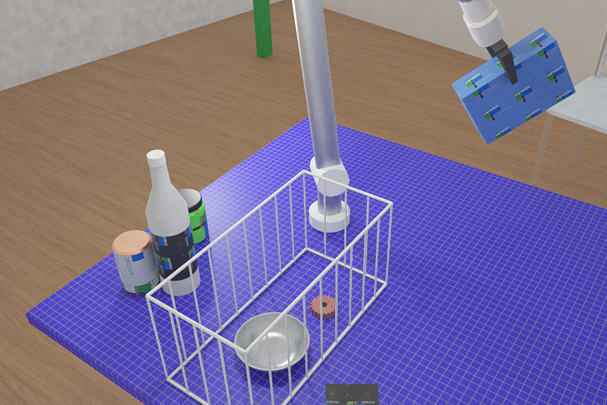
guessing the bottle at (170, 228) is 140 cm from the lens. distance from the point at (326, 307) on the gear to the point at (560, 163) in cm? 219.6
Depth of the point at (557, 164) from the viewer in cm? 293.8
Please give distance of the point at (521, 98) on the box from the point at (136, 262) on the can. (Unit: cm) 83.7
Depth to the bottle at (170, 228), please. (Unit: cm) 109.8
